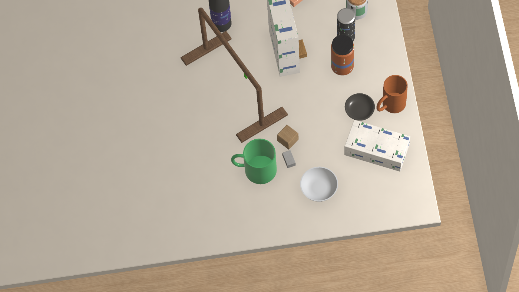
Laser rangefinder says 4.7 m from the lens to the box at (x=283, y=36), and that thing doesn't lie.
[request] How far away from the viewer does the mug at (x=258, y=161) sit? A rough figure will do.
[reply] approximately 4.8 m
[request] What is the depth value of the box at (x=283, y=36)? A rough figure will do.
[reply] 4.7 m
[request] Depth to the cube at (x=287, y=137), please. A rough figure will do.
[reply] approximately 4.8 m
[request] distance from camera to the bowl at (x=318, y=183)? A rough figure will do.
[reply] approximately 4.7 m
